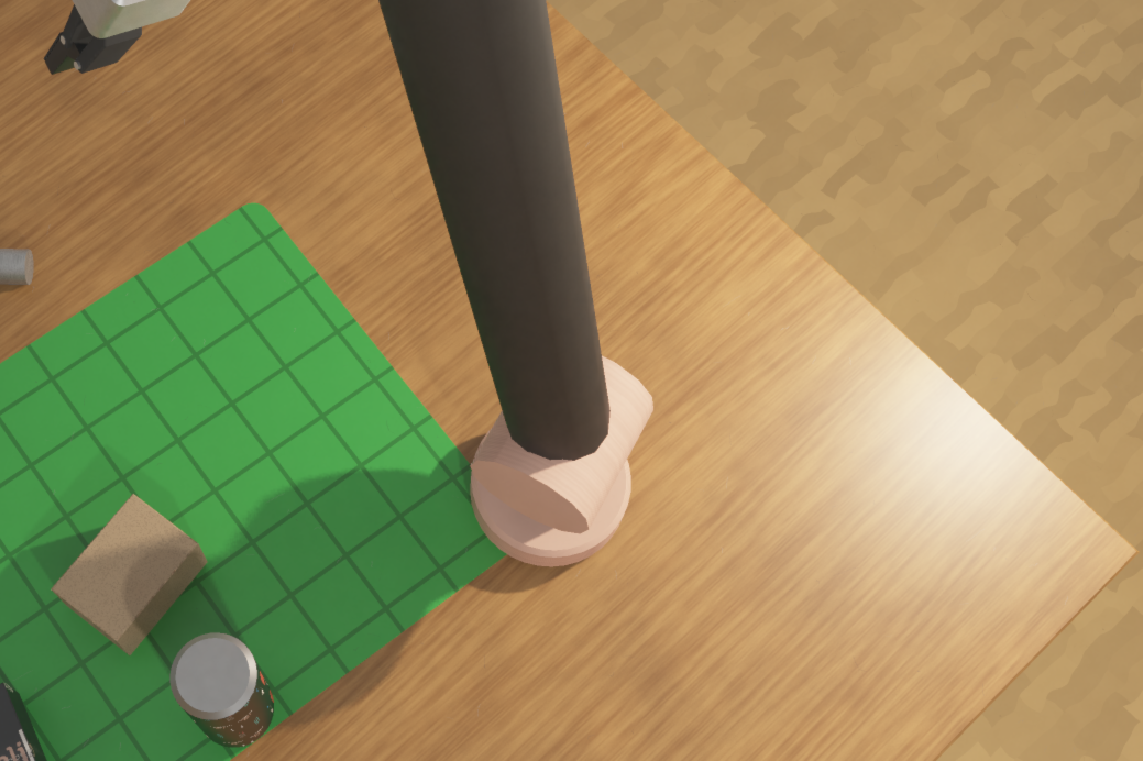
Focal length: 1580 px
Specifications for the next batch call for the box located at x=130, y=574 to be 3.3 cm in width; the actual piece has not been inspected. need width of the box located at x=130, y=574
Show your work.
Distance ≈ 106.7 cm
Edge pixels: (89, 623), (171, 524)
Apparent size = √((171 − 89)² + (623 − 524)²) = 129 px
True size = distance × apparent size ÷ focal length = 106.7 × 129 ÷ 1580 = 8.7 cm
